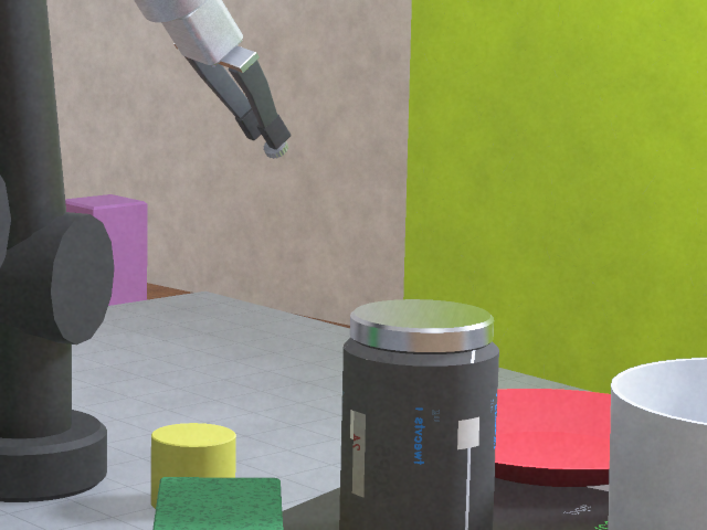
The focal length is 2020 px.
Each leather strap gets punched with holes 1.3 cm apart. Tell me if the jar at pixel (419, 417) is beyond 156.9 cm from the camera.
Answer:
No
